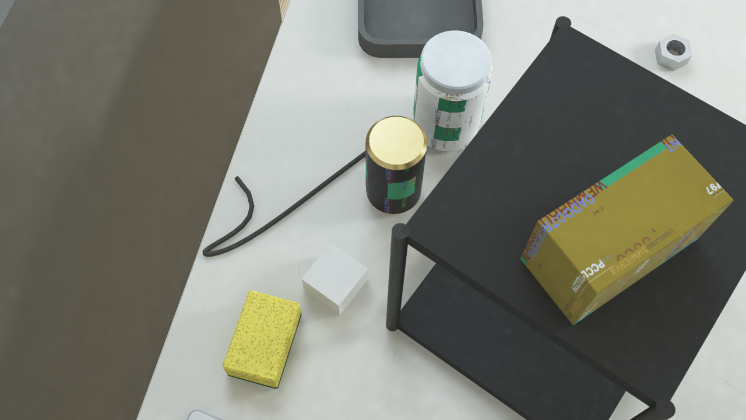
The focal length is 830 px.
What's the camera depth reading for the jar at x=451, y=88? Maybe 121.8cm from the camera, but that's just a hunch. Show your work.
True size ≈ 8.0 cm
Edges: (415, 84), (486, 96)
Apparent size = √((486 − 415)² + (96 − 84)²) = 72 px
Depth = focal length × true size ÷ apparent size = 830 × 8.0 ÷ 72 = 92.2 cm
